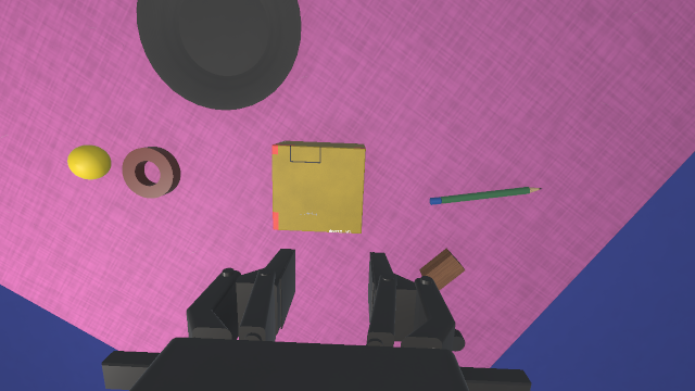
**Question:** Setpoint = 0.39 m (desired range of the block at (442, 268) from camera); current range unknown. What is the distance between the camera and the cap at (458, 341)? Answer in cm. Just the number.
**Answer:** 45.9

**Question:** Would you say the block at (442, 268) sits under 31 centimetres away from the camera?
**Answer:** no

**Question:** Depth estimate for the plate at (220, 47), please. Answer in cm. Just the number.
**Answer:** 39

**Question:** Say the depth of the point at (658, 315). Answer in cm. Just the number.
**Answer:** 122.8

